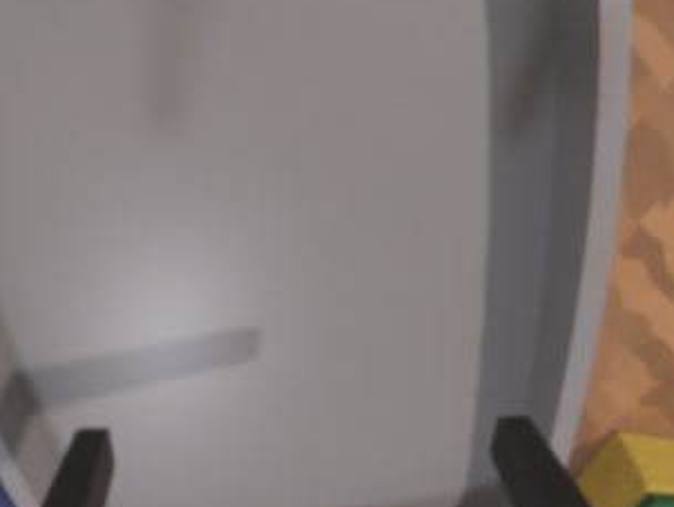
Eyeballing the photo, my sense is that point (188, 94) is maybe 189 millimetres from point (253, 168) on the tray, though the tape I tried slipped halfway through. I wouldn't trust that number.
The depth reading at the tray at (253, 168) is 140 millimetres.
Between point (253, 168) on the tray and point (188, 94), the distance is 22 millimetres.
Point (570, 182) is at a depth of 140 millimetres.
